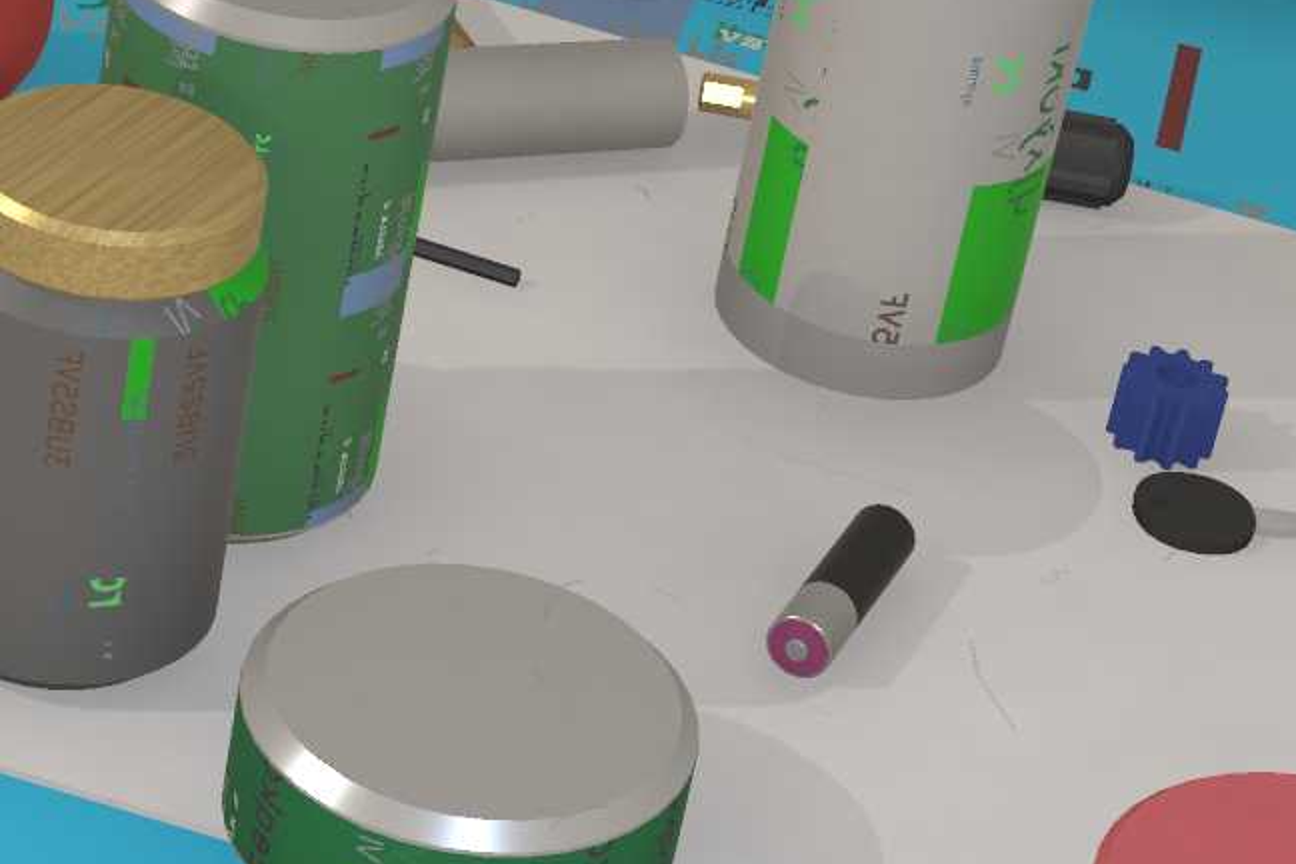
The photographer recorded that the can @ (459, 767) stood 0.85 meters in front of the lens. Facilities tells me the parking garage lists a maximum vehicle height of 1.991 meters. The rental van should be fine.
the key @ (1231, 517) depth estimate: 1.058 meters.
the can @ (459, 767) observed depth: 0.85 meters.
